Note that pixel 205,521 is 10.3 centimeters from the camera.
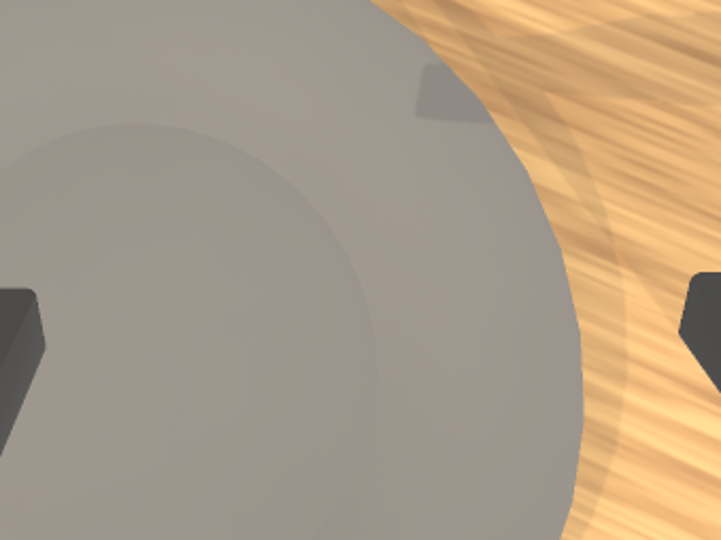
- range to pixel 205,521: 10.3 centimeters
